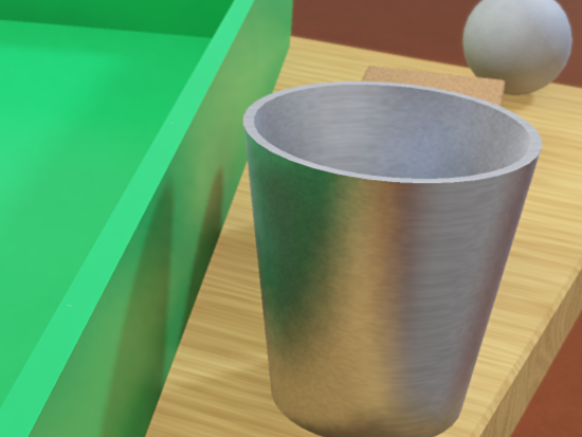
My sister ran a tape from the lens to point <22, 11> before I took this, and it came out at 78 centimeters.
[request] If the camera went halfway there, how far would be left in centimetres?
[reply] That comes to 39 centimeters.
